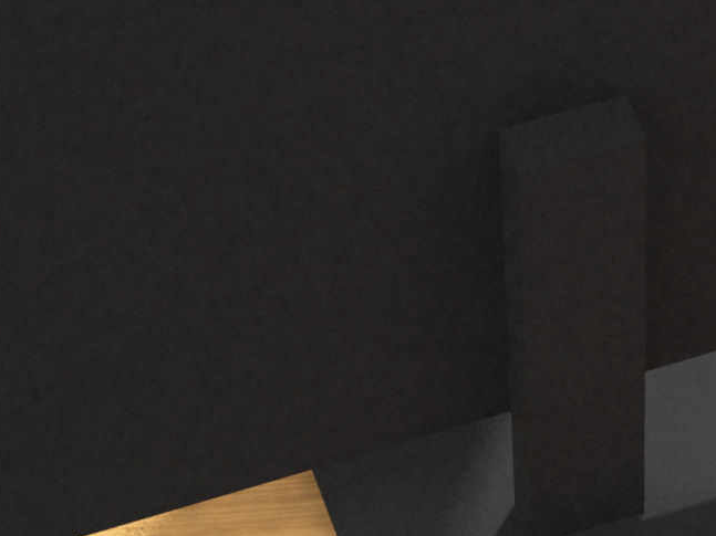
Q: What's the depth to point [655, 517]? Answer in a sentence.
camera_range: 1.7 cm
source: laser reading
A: It looks closer to 1.66m, so I'd double-check that 1.7 cm.
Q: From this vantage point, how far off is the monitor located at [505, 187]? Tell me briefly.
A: Depth: 1.48m.
